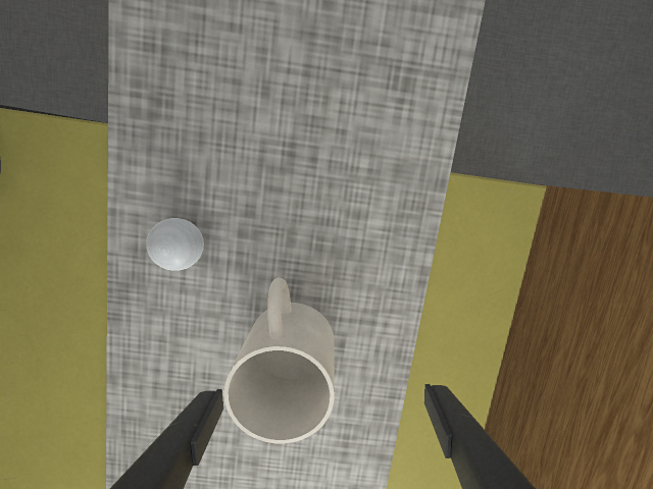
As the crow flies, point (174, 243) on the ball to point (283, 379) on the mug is 16 centimeters.
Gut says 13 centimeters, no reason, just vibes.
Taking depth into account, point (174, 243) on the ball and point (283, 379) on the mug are 16 centimeters apart.
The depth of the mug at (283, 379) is 34.9 centimeters.
